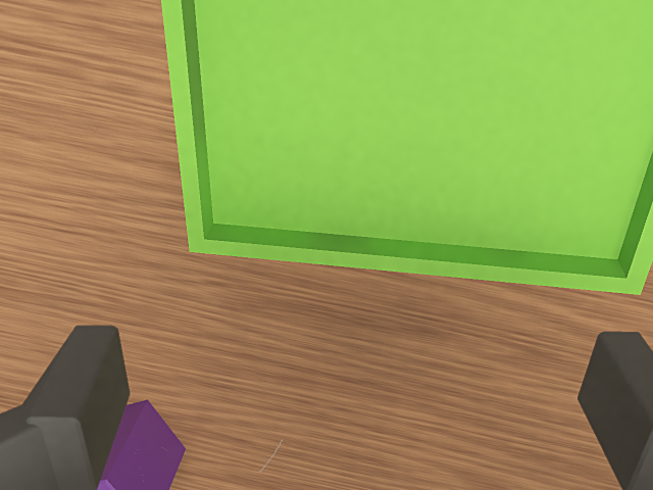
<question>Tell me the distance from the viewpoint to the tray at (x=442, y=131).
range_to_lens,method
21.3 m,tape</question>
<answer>Roughly 21.3 cm. The 21.3 m figure must have the wrong number or unit.</answer>
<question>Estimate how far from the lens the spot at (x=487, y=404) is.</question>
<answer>28 cm</answer>
